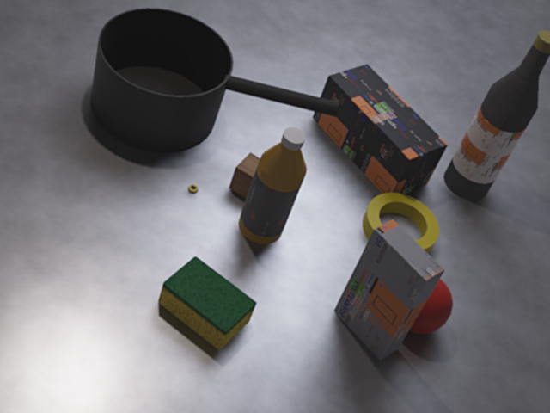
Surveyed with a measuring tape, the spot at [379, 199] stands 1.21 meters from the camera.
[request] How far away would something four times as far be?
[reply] 4.84 meters.
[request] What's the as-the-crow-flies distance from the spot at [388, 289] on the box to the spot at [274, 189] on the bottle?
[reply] 0.16 meters.
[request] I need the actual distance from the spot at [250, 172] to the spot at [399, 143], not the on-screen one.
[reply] 0.19 meters.
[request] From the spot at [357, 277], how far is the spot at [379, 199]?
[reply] 0.19 meters.
